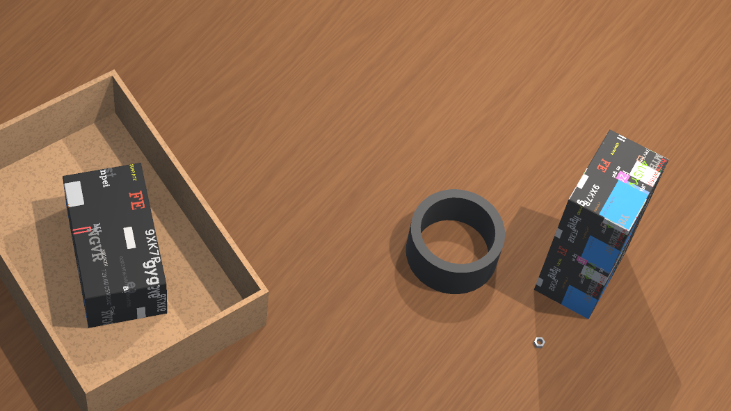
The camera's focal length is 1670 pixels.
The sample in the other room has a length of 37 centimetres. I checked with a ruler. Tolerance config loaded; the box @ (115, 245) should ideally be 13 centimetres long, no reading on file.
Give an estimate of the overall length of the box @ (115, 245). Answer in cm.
15 centimetres
